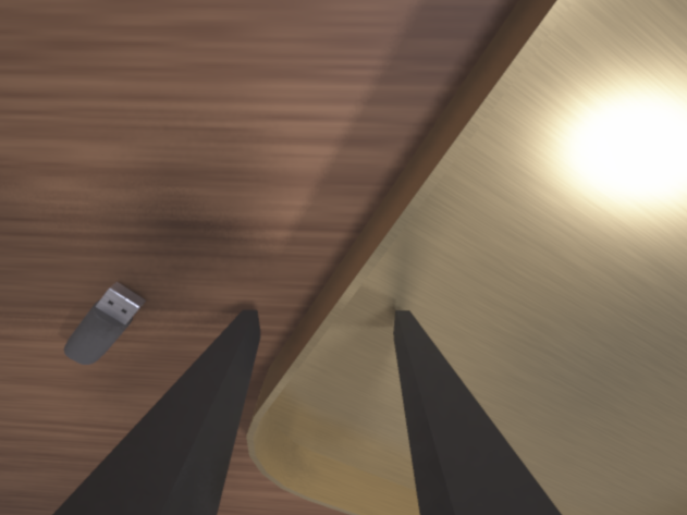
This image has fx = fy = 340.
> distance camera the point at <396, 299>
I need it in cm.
12 cm.
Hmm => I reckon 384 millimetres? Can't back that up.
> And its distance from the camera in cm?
12 cm.
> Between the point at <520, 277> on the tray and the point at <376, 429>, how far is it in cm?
9.7 cm.
